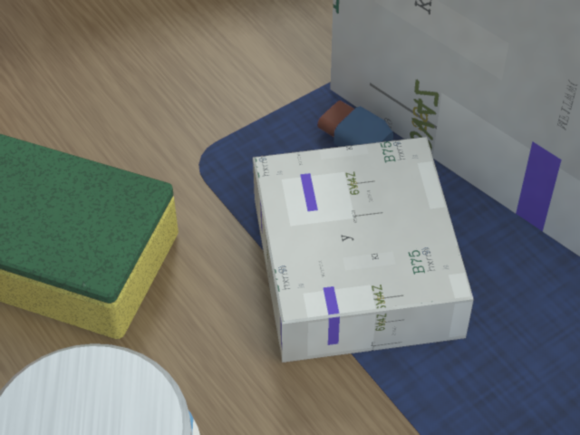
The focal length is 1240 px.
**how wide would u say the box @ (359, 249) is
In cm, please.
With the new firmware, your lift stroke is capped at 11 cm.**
7.1 centimetres

